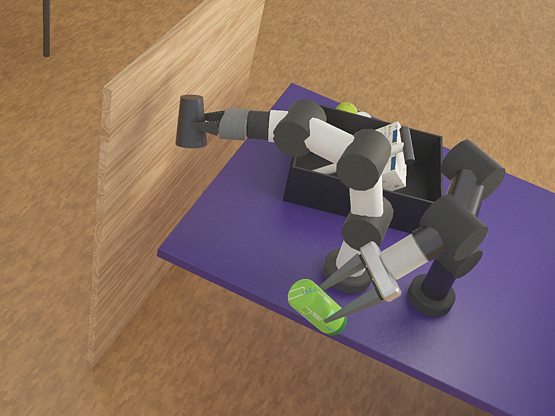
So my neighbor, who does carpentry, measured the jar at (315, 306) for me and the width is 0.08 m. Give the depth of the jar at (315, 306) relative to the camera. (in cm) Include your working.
Physical size ≈ 8.0 cm (from the question)
Edge pixels: (307, 319), (328, 295)
Size in the image = sqrt((328 - 307)^2 + (319 - 295)^2) = 32 px
Focal length ≈ 780 px
Depth = focal length * physical size / size in the image = 780 * 8.0 / 32 = 195.0 cm
